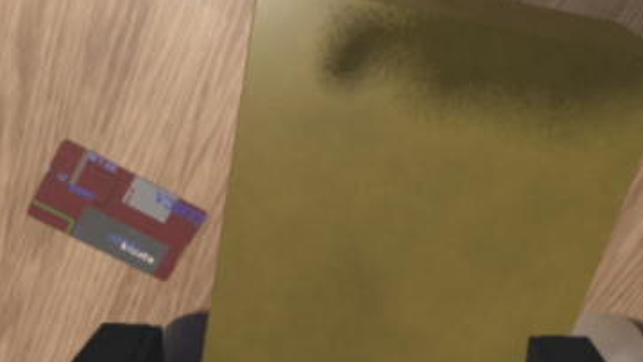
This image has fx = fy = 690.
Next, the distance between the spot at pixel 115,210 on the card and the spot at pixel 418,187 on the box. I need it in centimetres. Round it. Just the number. 18
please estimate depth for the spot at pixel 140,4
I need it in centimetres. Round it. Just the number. 34
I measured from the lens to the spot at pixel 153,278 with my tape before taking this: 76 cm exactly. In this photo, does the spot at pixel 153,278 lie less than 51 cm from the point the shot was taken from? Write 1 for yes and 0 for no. 0
